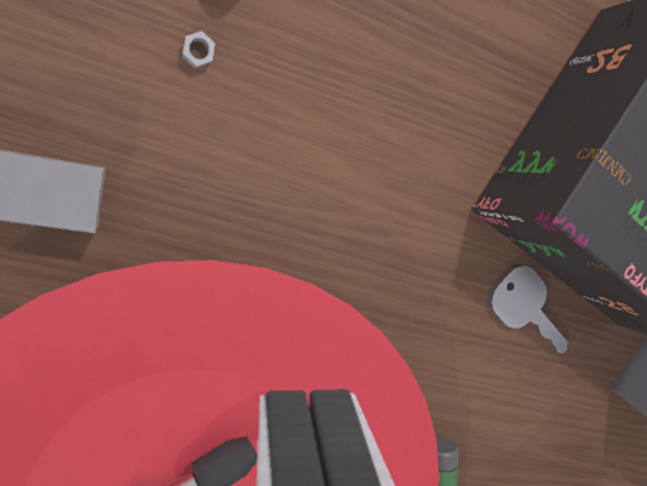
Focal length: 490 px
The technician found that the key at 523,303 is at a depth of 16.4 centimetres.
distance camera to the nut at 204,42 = 11.5 centimetres
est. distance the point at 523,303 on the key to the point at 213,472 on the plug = 10.7 centimetres
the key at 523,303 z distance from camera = 16.4 centimetres
